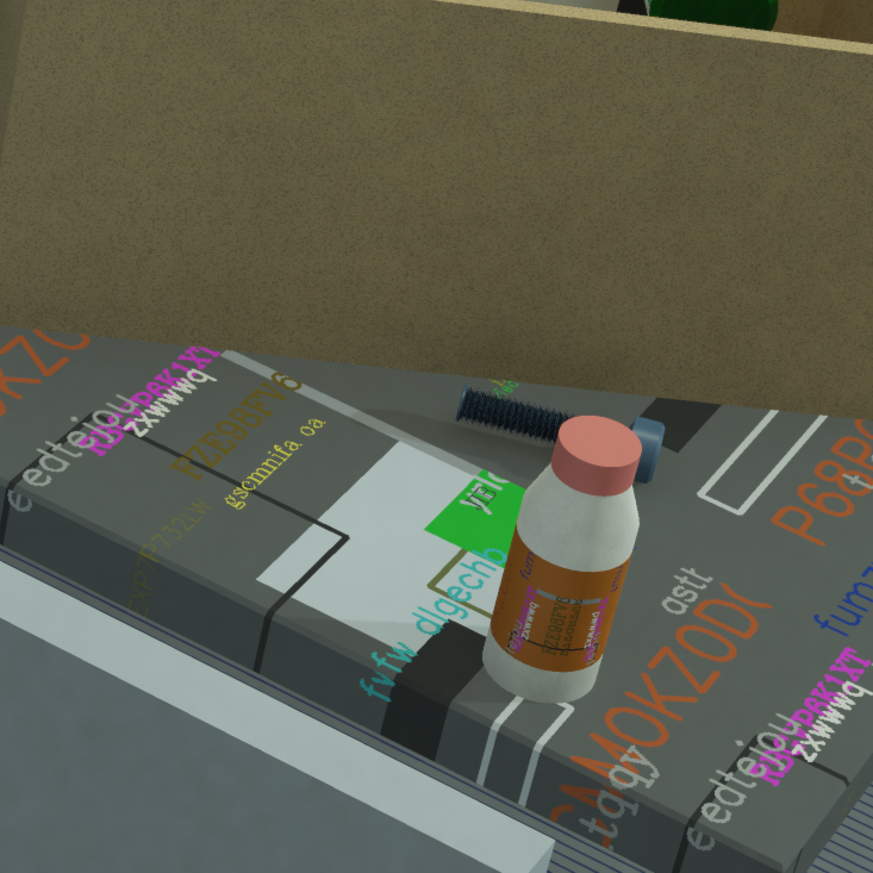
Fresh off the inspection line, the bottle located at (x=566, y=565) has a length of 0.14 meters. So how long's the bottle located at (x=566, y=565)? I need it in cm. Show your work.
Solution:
Actual size: about 14.0 cm (from the question)
No estimate is needed, so the answer is 14.0 cm.
